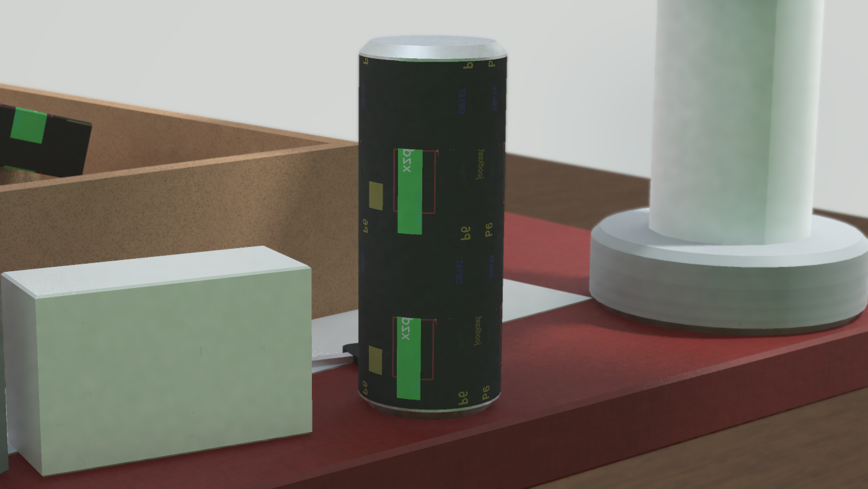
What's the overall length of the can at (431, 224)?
136 millimeters
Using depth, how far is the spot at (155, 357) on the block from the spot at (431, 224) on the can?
106 millimeters
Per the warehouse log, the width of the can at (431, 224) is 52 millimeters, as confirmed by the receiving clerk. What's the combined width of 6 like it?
312 millimeters
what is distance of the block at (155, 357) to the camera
551 millimeters
